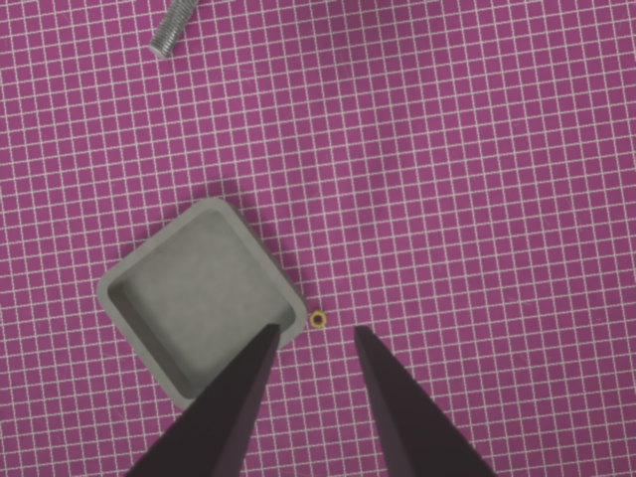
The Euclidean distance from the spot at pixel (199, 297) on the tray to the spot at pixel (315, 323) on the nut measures 8 cm.
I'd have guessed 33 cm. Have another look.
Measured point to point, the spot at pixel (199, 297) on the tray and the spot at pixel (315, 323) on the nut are 8 cm apart.
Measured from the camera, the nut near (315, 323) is 18 cm away.
